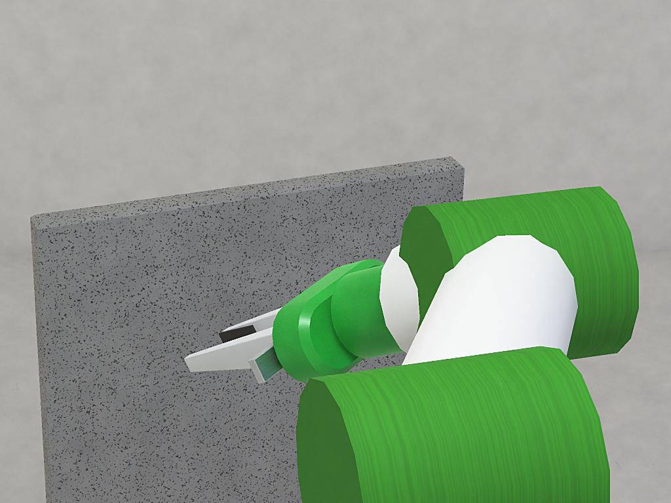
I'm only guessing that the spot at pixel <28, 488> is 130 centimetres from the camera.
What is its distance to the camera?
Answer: around 274 centimetres
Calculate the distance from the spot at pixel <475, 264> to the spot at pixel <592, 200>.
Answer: around 10.5 centimetres
